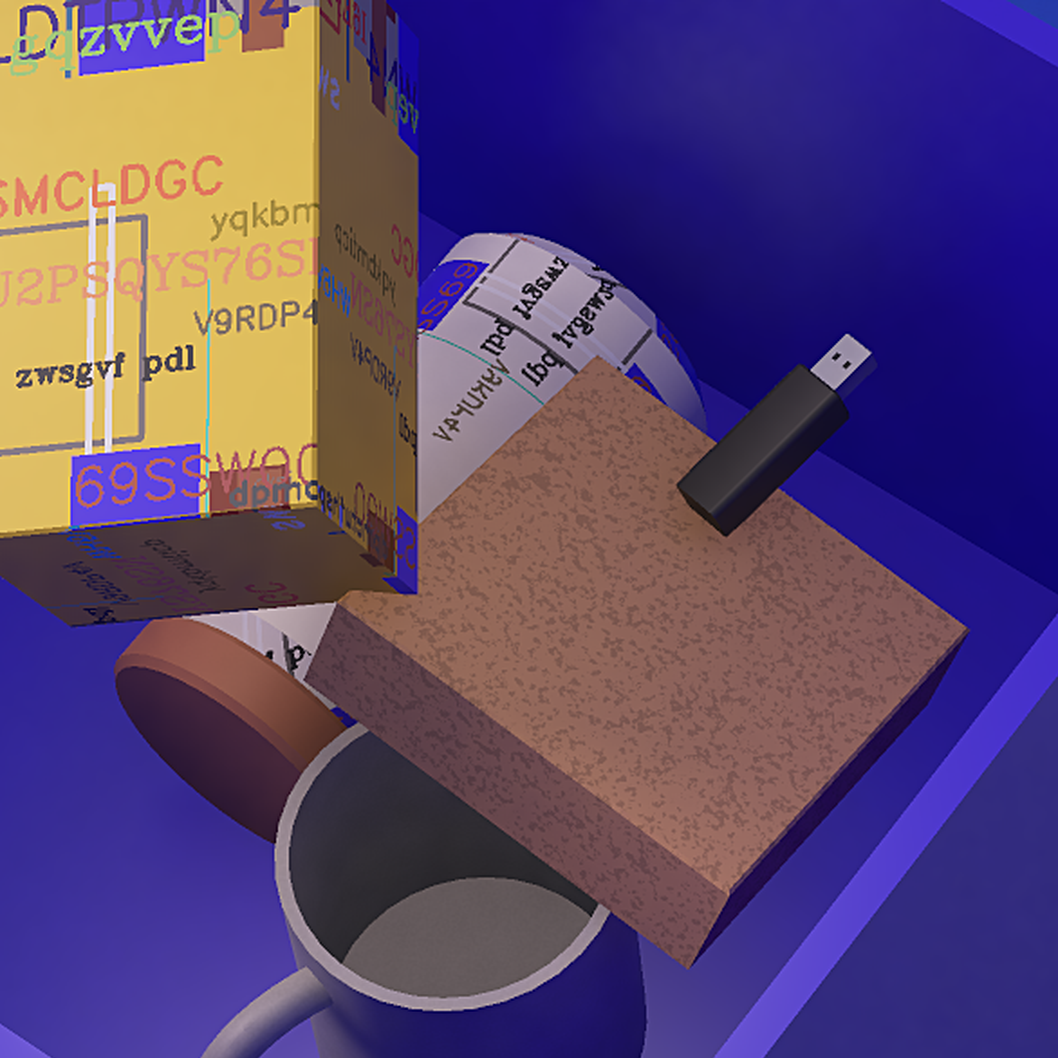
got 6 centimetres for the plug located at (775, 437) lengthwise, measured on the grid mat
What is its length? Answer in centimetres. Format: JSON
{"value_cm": 6}
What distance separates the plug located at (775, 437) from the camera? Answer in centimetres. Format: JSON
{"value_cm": 141.5}
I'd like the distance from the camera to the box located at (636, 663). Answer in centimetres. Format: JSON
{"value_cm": 139}
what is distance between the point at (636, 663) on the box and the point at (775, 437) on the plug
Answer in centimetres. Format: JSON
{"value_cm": 7}
